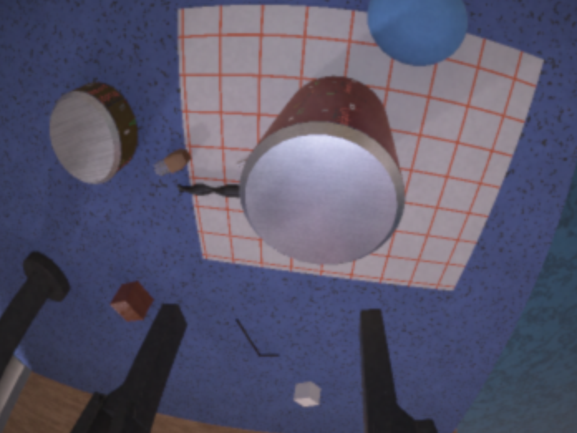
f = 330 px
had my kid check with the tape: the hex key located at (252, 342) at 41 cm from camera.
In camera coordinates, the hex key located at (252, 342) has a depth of 41 cm.
